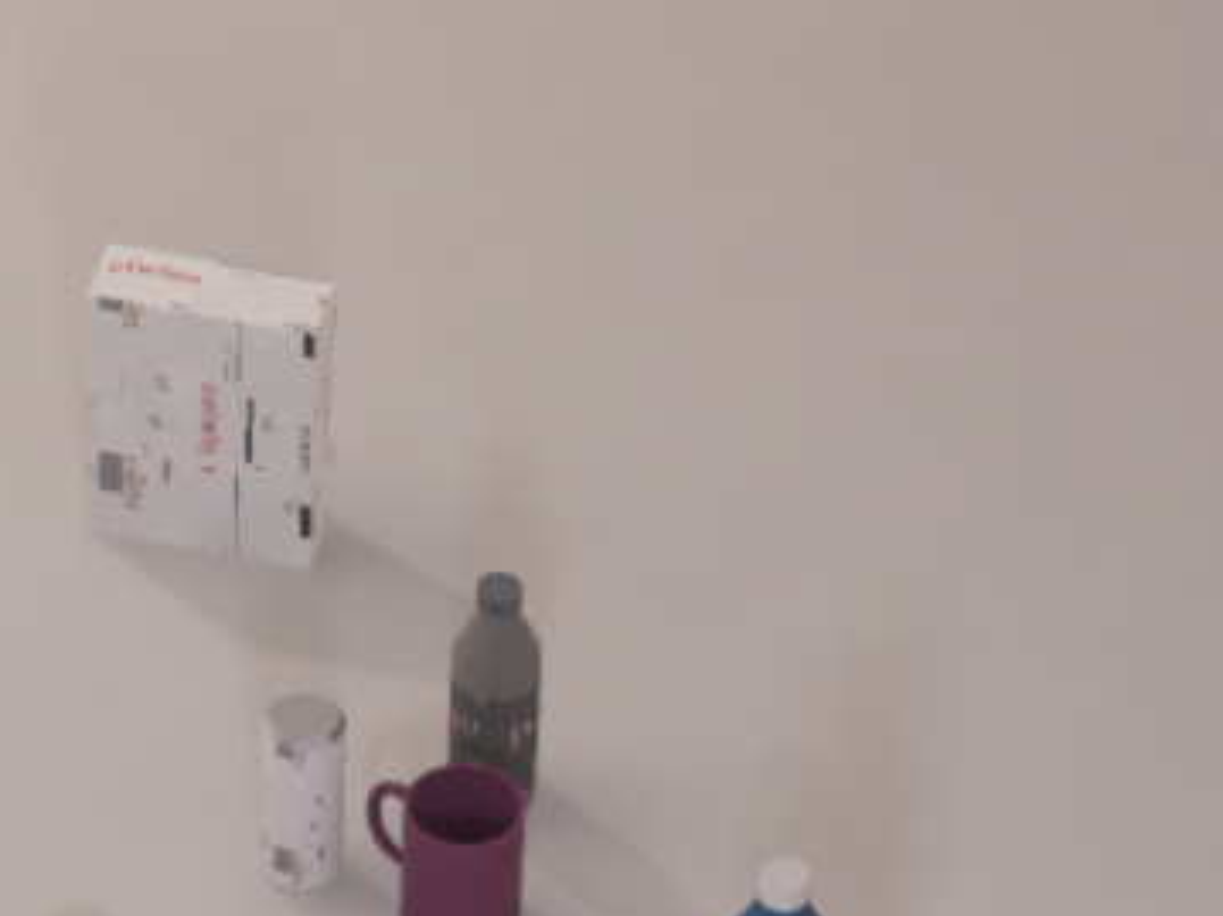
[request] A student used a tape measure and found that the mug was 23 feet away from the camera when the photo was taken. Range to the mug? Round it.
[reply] 23 feet
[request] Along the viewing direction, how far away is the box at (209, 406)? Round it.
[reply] 24 feet
